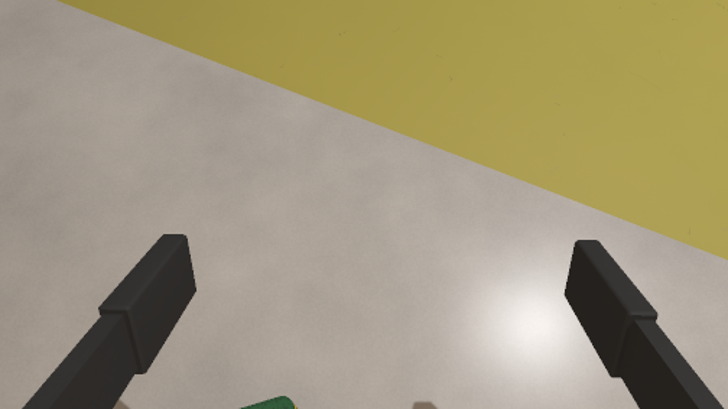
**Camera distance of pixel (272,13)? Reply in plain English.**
Relative to the camera, pixel (272,13) sits at a depth of 25.5 cm.

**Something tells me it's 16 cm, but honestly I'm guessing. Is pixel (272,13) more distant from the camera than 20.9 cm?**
yes

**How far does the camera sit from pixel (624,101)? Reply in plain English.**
The distance from the camera to pixel (624,101) is 22.8 cm.

